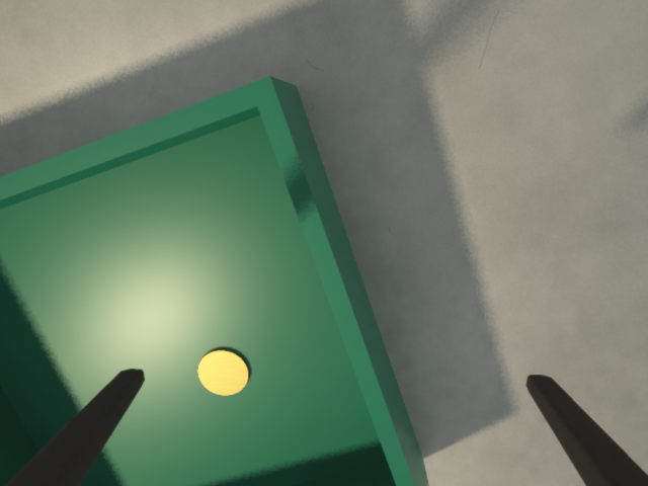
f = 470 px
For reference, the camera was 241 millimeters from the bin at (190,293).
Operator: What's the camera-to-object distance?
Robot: 241 millimeters
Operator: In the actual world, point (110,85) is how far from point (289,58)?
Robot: About 84 millimeters
